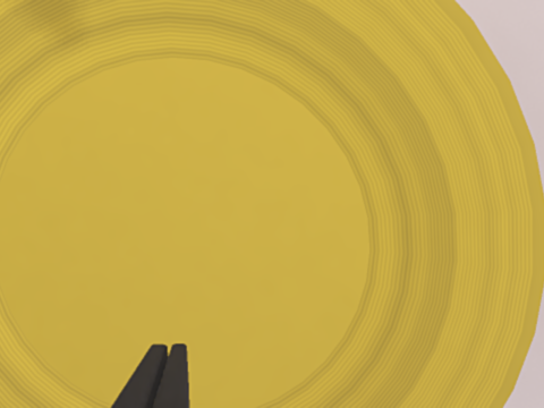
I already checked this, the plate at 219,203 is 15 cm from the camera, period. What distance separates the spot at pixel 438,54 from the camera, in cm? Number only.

12.7

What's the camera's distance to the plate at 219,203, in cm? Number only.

15

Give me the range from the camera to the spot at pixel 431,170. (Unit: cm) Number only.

14

